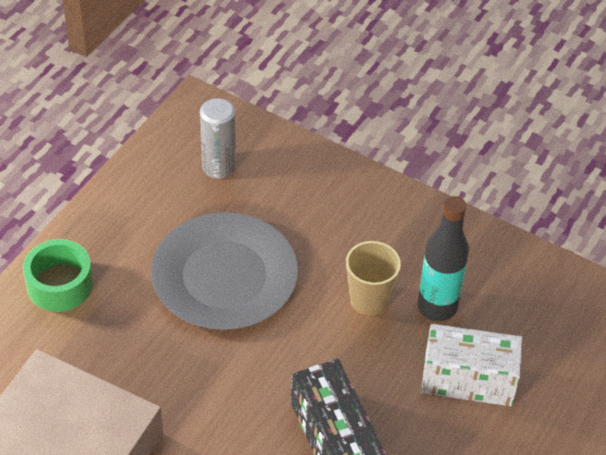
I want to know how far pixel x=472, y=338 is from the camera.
1.94 m.
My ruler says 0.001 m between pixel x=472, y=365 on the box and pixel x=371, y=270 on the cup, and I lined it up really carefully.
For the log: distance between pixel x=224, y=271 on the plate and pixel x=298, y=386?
I'd say 0.28 m.
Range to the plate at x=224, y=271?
About 2.09 m from the camera.
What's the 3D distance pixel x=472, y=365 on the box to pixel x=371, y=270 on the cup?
It looks closer to 0.23 m, so I'd double-check that 0.001 m.
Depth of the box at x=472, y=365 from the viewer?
Roughly 1.91 m from the viewpoint.
